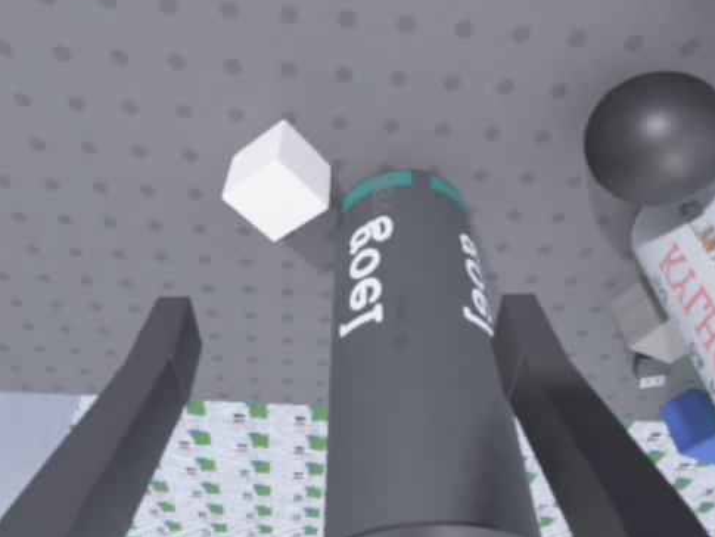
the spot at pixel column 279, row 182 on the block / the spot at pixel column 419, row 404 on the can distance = 0.087 metres
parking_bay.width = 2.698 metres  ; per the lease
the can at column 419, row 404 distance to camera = 0.138 metres
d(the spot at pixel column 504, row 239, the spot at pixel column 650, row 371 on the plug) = 0.124 metres
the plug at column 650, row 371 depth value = 0.294 metres
